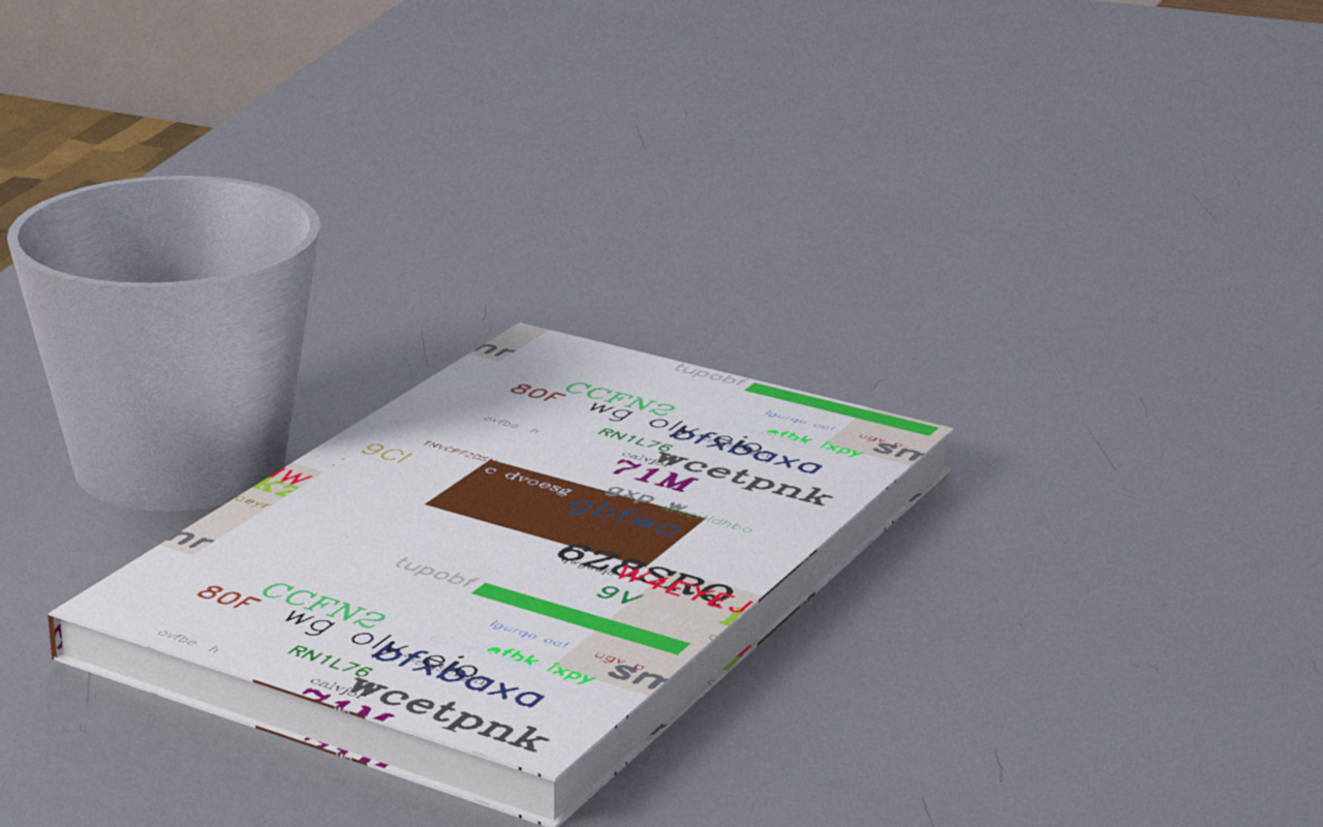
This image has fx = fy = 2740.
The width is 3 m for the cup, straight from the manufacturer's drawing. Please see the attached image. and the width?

About 3 in, going by the photo. Is 3 m a typo?

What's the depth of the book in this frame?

Roughly 30 in

